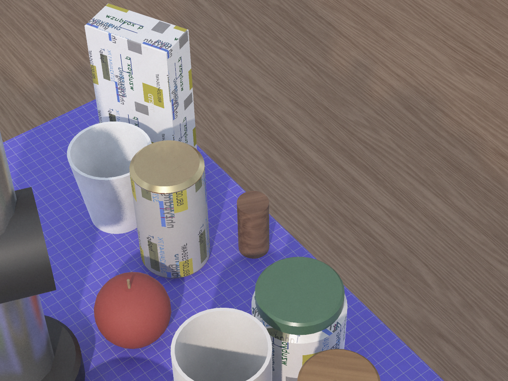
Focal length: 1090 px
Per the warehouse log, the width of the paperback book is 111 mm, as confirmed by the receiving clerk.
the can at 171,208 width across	64 mm
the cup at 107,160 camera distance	1073 mm
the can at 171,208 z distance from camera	952 mm
